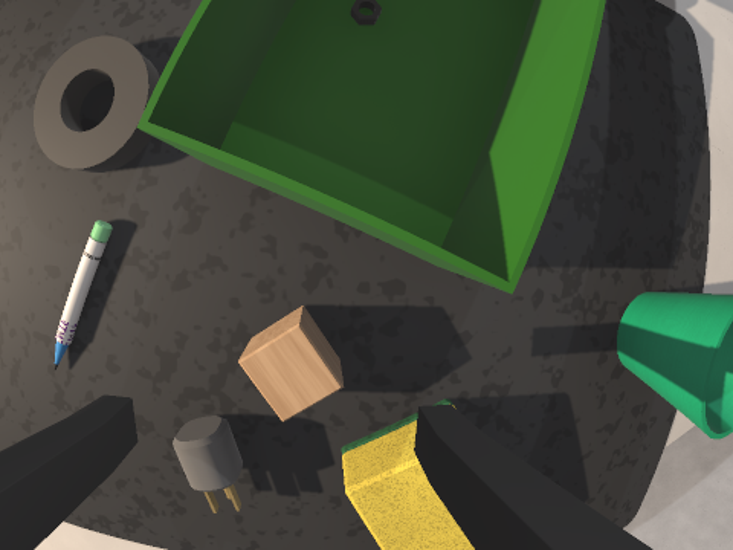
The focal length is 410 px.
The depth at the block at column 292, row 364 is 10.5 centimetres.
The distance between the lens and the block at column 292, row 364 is 10.5 centimetres.
